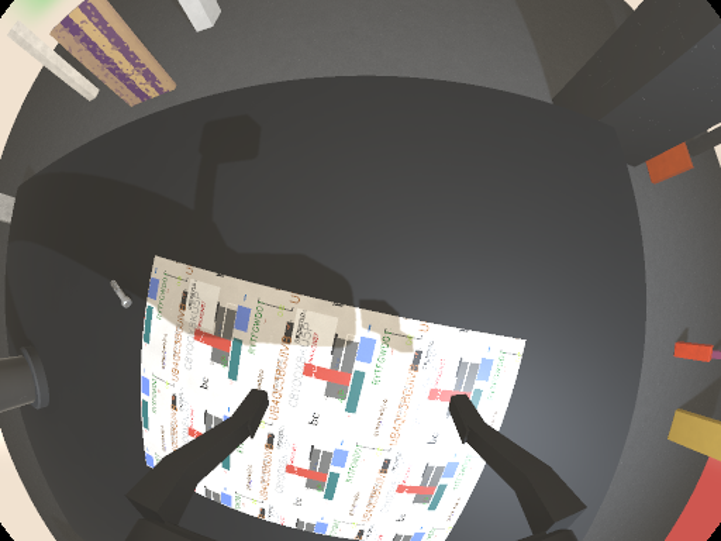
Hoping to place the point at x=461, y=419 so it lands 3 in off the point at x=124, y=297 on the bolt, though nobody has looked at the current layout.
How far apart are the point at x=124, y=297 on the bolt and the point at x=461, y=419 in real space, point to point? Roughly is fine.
10 in
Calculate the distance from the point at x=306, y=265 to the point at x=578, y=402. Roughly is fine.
10 in
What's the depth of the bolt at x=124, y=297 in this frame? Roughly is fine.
7 in
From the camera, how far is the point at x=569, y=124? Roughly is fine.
7 in
